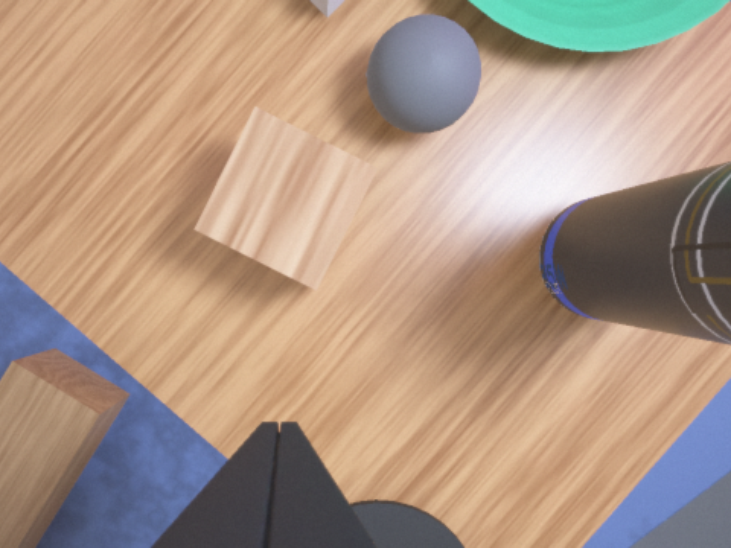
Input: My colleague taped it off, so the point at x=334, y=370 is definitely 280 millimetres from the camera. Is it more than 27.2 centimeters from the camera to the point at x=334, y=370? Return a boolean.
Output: True
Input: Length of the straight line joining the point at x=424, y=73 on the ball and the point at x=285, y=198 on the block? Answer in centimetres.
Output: 7.4
